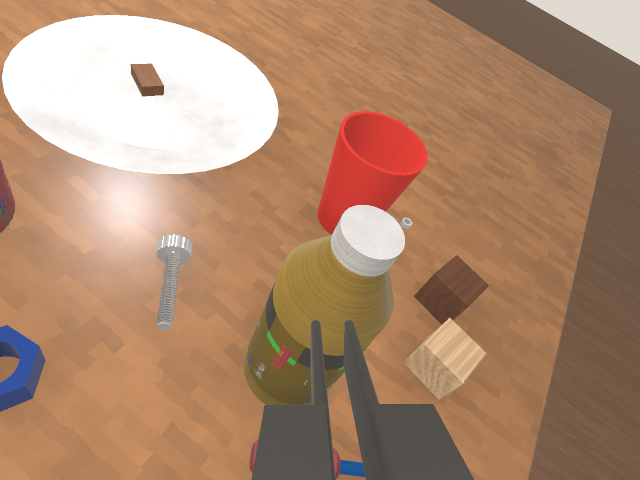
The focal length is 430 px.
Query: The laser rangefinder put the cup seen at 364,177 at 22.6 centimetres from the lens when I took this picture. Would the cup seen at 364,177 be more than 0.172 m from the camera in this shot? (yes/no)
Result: yes
